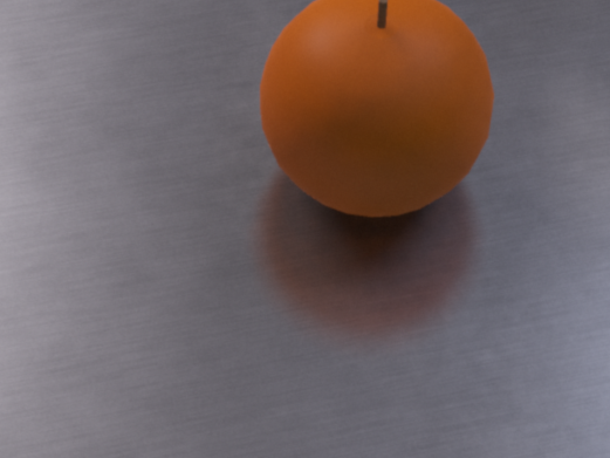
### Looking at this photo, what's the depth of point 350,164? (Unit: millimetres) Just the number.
564

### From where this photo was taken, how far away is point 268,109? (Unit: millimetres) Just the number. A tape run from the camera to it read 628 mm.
628

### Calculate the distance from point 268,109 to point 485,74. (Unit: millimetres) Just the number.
67

